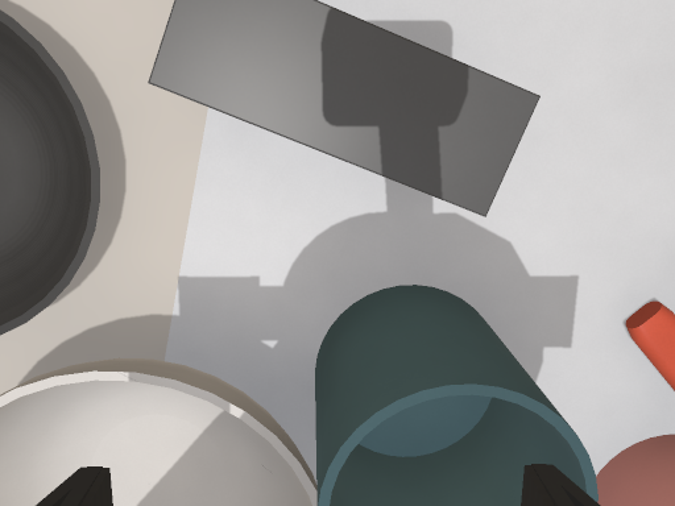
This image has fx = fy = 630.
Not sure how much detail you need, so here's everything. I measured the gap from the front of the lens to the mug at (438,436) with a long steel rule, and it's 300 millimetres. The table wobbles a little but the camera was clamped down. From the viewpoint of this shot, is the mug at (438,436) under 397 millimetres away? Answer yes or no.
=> Yes.
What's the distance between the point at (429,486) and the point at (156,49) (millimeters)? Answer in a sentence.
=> I get 219 millimetres.
